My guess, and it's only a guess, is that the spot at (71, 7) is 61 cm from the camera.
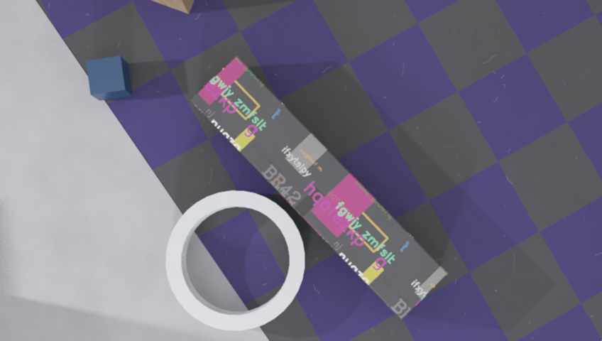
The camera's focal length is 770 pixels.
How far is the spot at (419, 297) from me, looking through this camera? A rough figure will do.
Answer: 52 cm
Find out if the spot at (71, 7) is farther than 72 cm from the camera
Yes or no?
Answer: No
